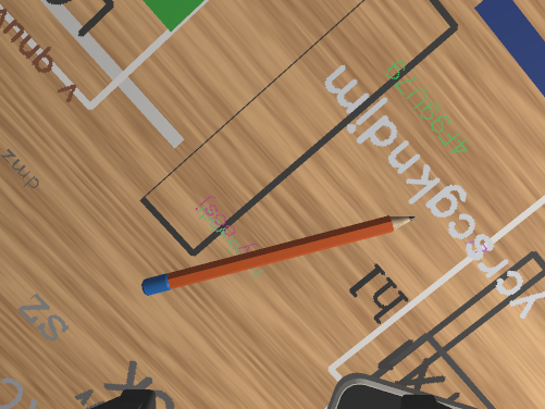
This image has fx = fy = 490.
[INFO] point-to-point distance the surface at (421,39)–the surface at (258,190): 0.09 m
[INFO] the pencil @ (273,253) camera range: 0.22 m
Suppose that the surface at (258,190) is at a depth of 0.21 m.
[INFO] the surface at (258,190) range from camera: 0.21 m
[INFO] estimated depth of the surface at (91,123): 0.2 m
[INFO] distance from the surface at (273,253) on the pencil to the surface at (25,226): 0.11 m
